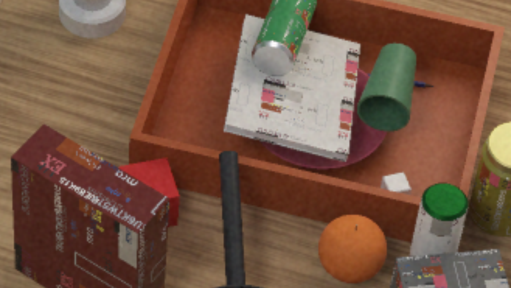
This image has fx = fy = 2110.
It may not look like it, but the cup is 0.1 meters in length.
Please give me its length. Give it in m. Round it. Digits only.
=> 0.1
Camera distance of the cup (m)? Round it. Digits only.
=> 2.4
